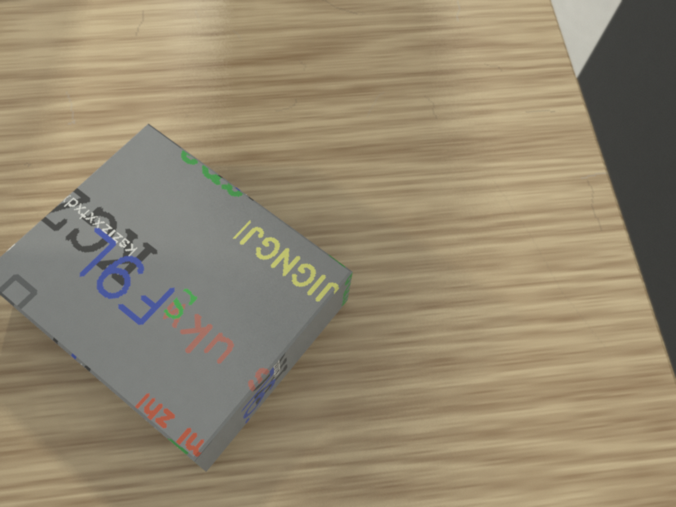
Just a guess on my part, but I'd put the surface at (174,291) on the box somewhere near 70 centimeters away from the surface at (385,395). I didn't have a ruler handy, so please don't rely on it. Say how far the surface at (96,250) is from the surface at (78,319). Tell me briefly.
Straight line: 2.2 centimeters.
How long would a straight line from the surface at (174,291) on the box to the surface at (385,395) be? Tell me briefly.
Around 7.6 centimeters, point to point.
